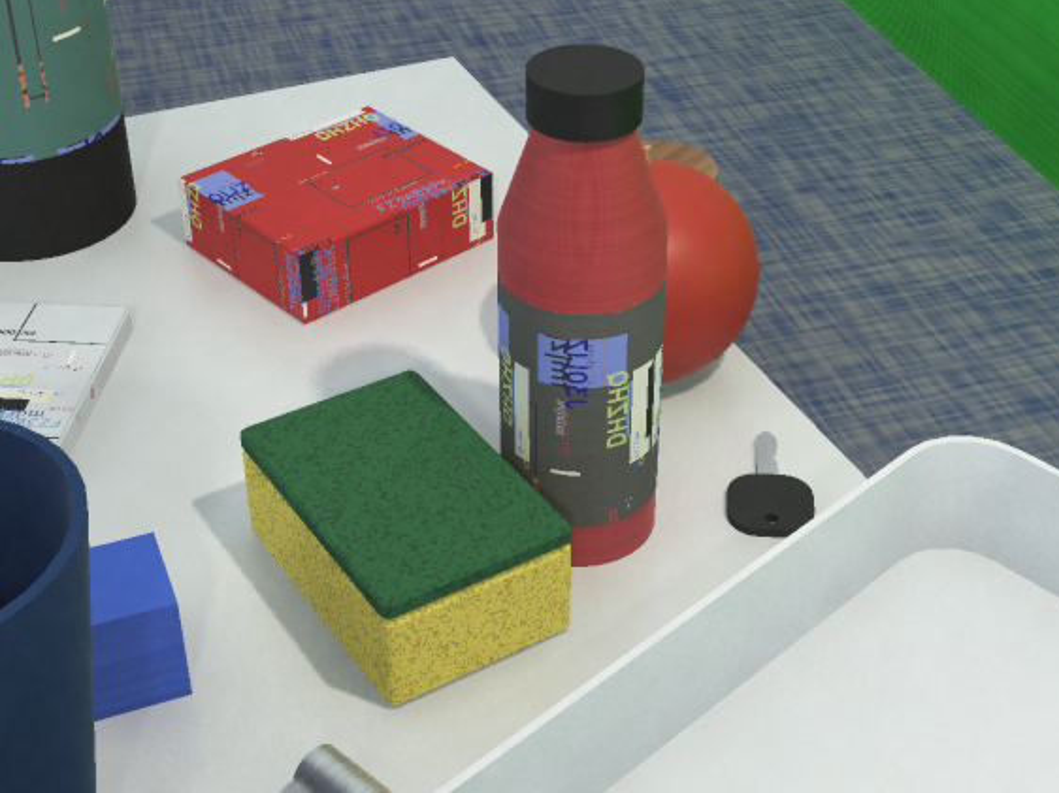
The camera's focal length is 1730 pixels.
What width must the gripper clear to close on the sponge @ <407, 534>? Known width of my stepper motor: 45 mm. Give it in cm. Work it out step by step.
Depth ~ 47.6 cm
Edge pixels: (309, 603), (498, 456)
Size in the image = sqrt((498 - 309)**2 + (603 - 456)**2) = 239 px
Physical size = depth * size in the image / focal length = 47.6 * 239 / 1730 = 6.6 cm
